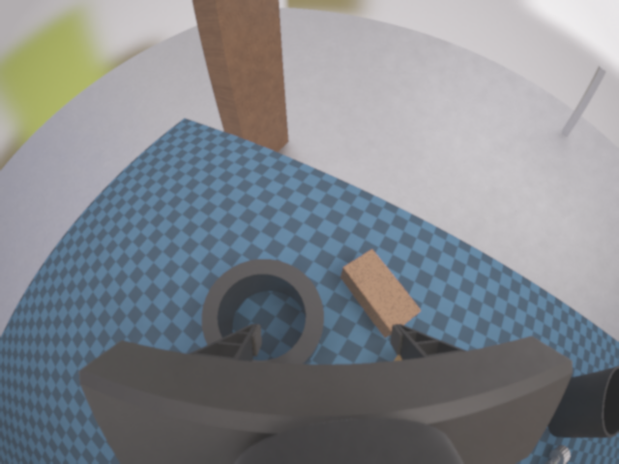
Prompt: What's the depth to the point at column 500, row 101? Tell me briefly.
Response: Close to 191 cm.

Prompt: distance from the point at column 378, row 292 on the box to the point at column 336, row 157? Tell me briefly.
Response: Estimated: 123 cm.

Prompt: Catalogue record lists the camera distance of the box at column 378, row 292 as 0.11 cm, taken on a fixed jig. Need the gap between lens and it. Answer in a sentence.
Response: 0.11 cm can't be right. It looks like about 24 cm.

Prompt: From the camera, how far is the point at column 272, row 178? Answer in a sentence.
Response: That's 35 cm.

